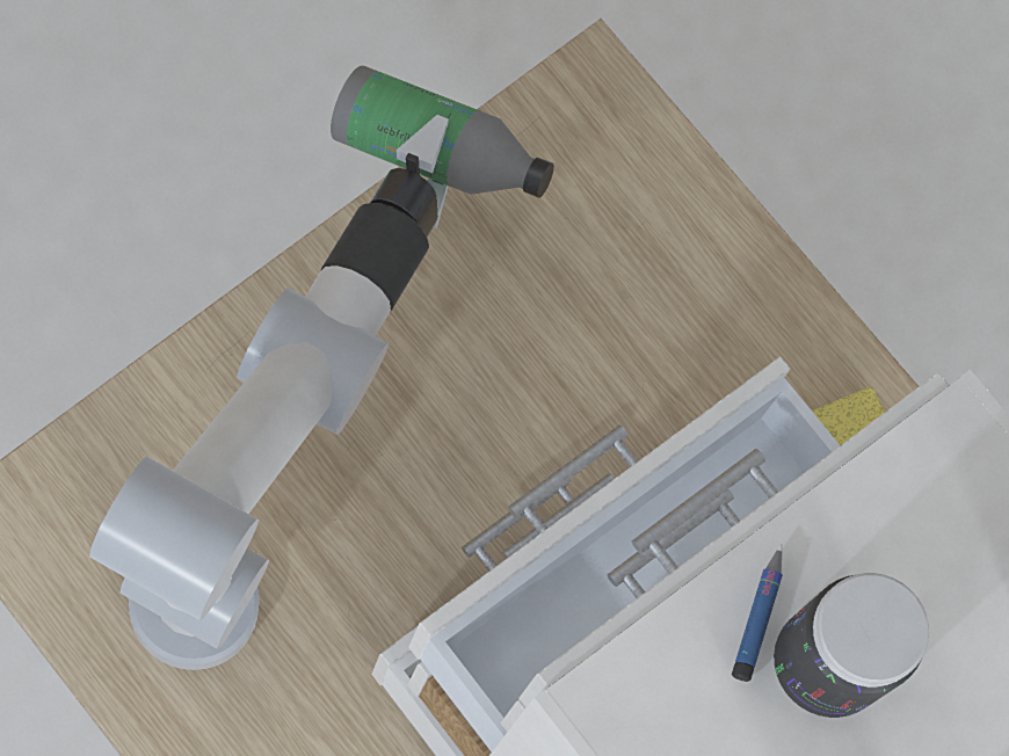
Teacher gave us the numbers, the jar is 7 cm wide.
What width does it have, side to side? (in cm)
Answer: 7
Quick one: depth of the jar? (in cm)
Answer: 166
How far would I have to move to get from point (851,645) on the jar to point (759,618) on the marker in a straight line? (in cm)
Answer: 12
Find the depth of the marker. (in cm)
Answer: 177
